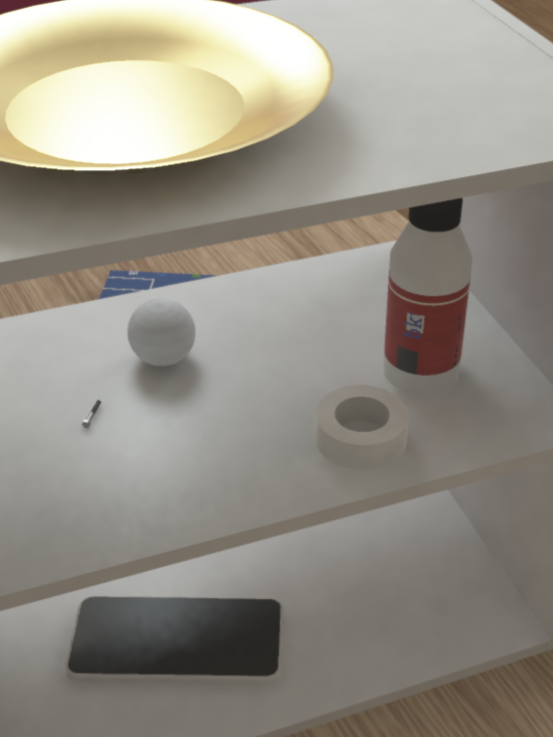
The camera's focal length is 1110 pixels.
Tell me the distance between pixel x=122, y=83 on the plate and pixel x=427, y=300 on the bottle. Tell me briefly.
About 0.21 meters, straight-line.
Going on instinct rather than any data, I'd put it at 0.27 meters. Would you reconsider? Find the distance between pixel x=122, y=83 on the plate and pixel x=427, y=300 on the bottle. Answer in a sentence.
The distance is about 0.21 meters.
